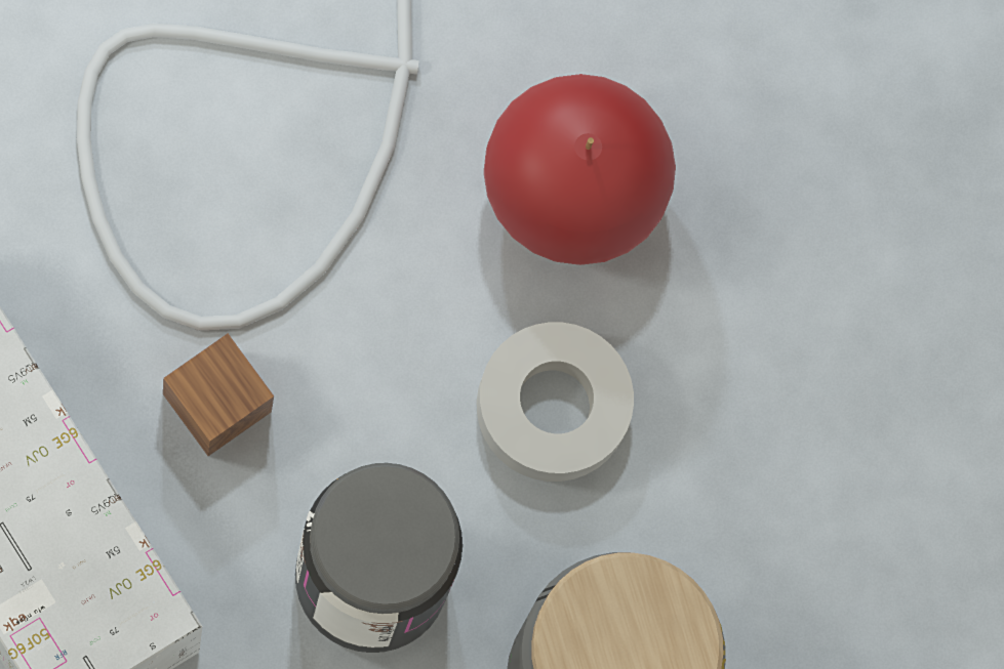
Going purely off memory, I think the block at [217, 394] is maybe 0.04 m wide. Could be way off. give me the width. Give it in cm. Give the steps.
Depth ≈ 195.6 cm
Edge pixels: (181, 420), (254, 368)
Apparent span = √((254 − 181)² + (420 − 368)²) = 90 px
Focal length ≈ 4600 px
Actual span = depth × apparent span / focal length = 195.6 × 90 / 4600 = 3.8 cm
